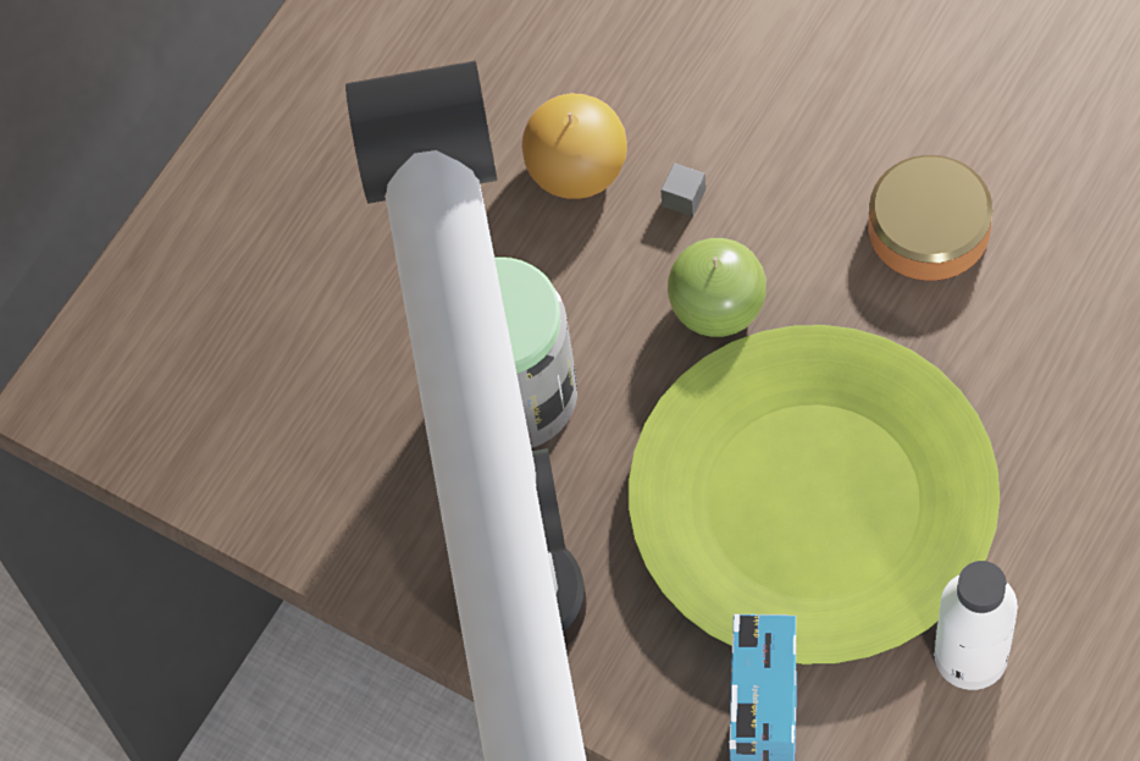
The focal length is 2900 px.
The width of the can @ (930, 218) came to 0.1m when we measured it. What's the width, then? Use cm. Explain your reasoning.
Real size ~ 10.0 cm (as stated)
So the width is 10.0 cm.
